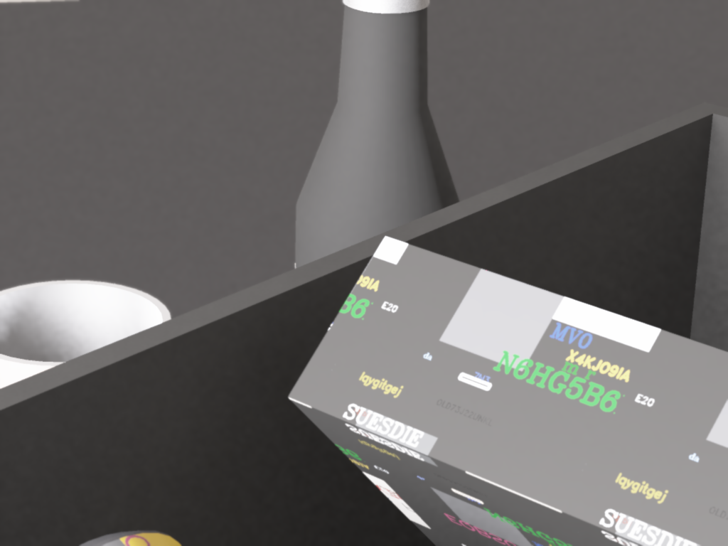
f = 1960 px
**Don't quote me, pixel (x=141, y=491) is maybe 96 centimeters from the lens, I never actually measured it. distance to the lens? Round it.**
53 centimeters

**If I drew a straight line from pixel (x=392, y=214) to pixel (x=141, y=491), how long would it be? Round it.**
18 centimeters

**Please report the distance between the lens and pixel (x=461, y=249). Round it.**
62 centimeters

